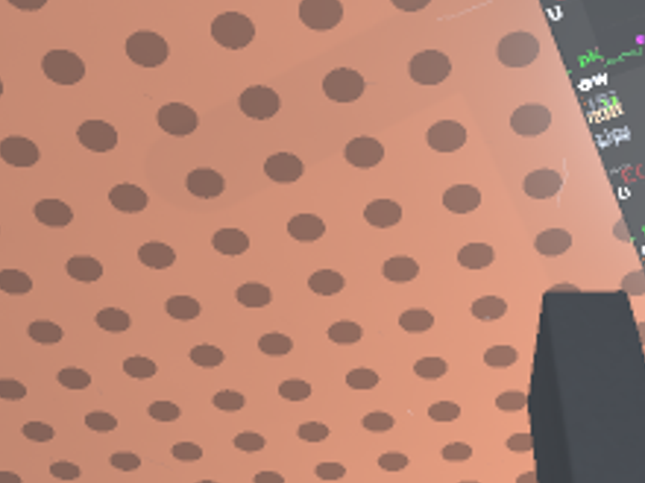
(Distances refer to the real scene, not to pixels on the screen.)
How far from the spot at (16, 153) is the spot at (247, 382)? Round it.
Somewhere around 5 inches.
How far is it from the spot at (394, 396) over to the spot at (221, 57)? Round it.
6 inches or so.
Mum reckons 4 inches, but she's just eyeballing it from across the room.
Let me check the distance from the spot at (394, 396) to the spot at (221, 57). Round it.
Somewhere around 6 inches.
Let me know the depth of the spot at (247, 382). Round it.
Depth: 16 inches.
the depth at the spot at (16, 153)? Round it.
Approximately 14 inches.
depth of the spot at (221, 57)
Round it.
Estimated at 13 inches.
